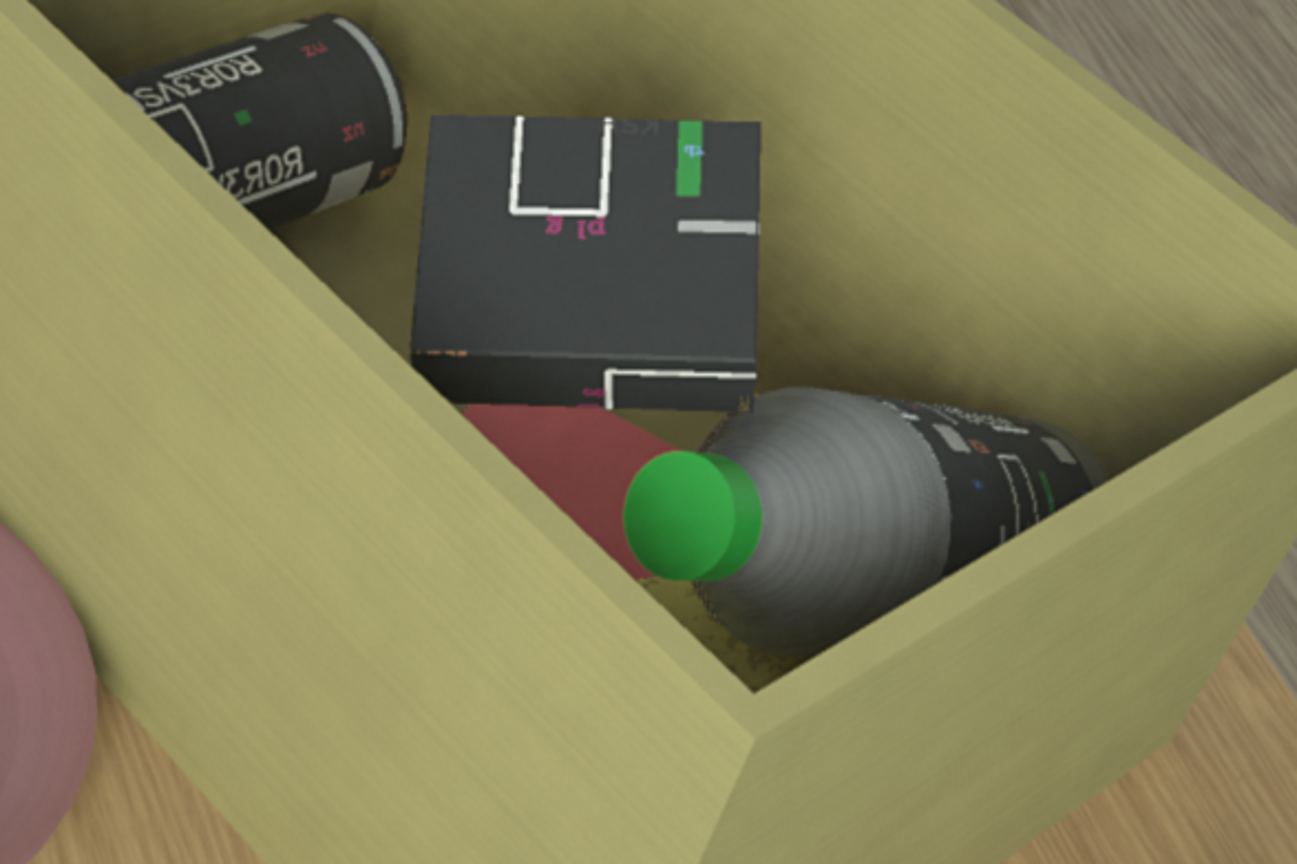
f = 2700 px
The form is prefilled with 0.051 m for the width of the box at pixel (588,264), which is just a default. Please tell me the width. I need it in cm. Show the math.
Distance ≈ 66.0 cm
Edge pixels: (419, 257), (757, 267)
Span in the image = √((757 − 419)² + (267 − 257)²) = 338 px
Actual span = distance × span in the image ÷ focal length = 66.0 × 338 ÷ 2700 = 8.3 cm
